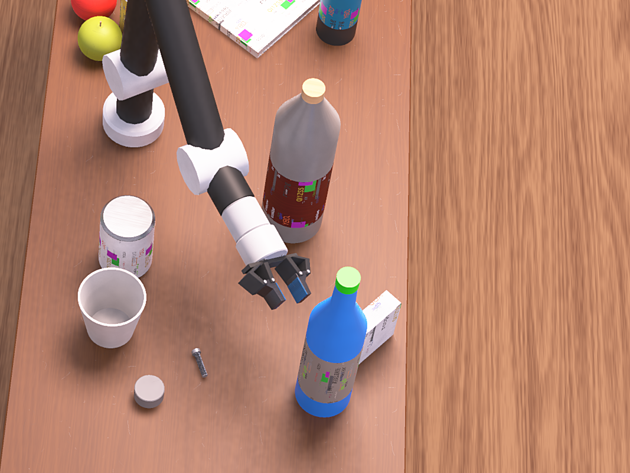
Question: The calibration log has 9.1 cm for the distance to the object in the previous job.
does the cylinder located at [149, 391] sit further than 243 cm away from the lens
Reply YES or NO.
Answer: YES.

